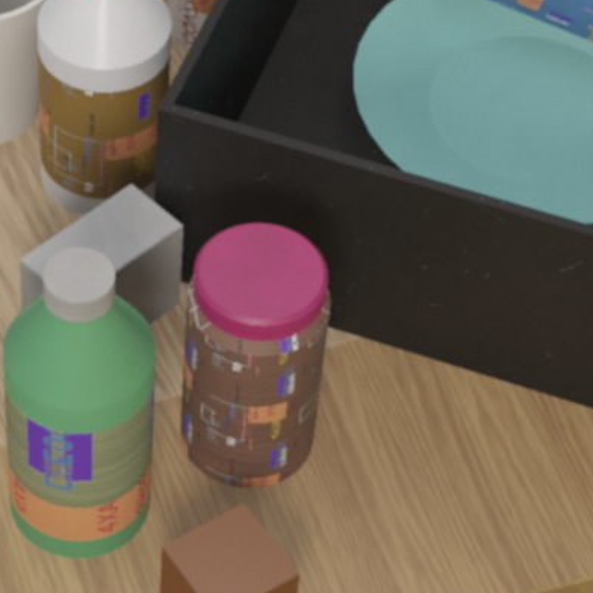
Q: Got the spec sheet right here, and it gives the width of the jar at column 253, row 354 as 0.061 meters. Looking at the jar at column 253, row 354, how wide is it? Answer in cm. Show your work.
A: Real size = 6.1 cm, as given
Answer: 6.1 cm
